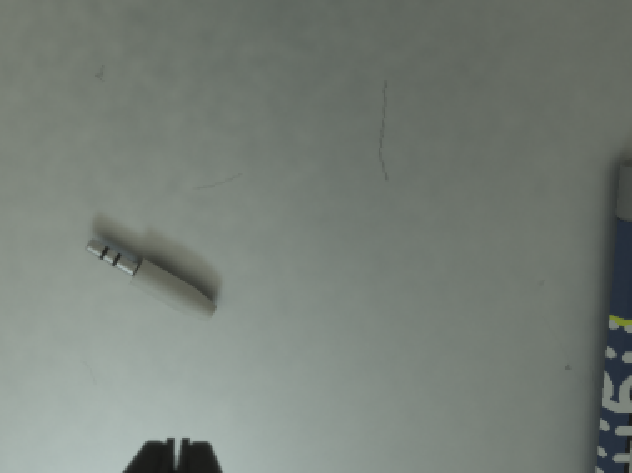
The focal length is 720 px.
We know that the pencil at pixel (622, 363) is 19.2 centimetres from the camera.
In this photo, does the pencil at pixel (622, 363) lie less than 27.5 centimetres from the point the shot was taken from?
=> yep
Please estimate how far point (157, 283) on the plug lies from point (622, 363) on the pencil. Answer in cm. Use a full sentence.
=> In the real scene, point (157, 283) on the plug and point (622, 363) on the pencil are separated by 11.8 centimetres, point to point.
